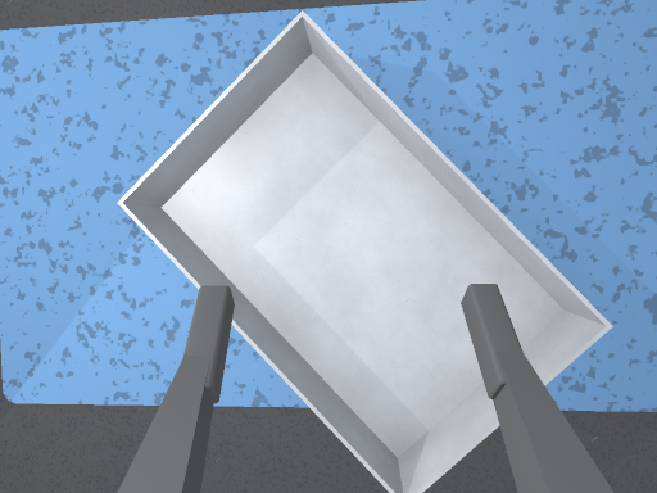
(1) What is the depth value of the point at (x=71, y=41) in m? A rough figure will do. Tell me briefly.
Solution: Maybe 0.35 m.
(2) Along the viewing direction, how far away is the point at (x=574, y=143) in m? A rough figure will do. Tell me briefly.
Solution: Roughly 0.32 m from the viewpoint.
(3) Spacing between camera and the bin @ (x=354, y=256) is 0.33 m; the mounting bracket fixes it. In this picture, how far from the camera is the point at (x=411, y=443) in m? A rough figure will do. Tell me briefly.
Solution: The depth is 0.33 m.
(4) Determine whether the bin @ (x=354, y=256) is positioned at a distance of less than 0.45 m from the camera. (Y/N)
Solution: Y.
